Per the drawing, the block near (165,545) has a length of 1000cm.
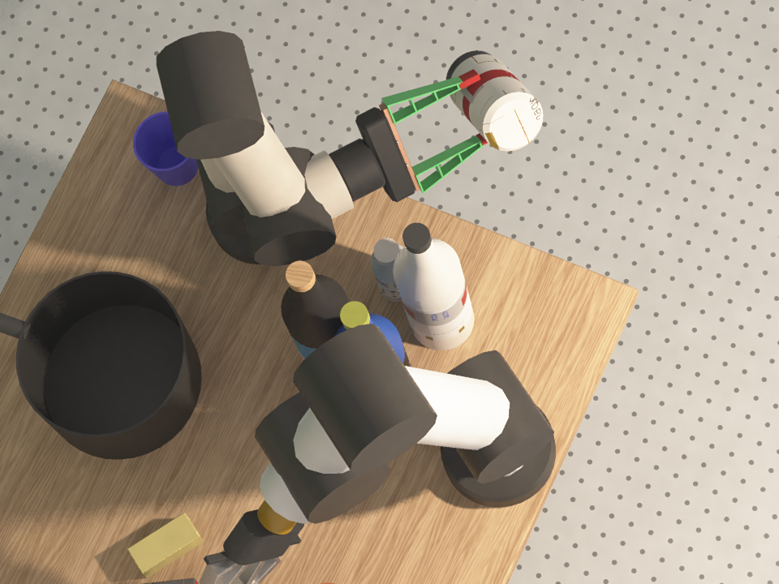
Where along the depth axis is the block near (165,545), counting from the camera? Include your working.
1000cm can't be right, so I'll go by the picture.
Actual span ~ 7.8 cm
Opposite edges: (136, 563), (194, 526)
Span in the image = sqrt((194 - 136)**2 + (563 - 526)**2) = 69 px
Focal length ~ 2530 px
Depth = focal length * actual span / span in the image = 2530 * 7.8 / 69 = 286.0 cm
